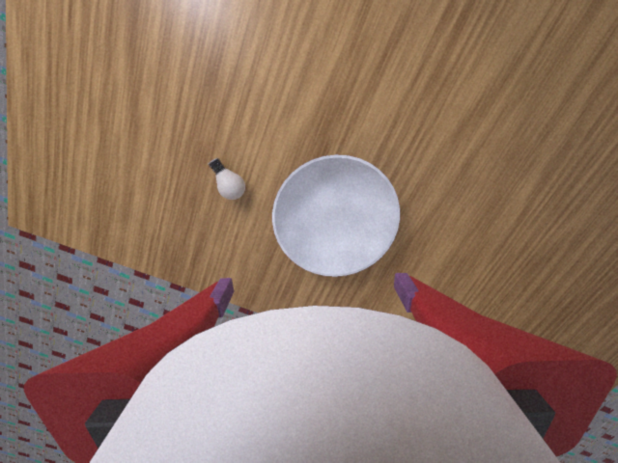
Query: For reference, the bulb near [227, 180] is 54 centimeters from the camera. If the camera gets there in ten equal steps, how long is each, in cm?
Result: 5.4 centimetres
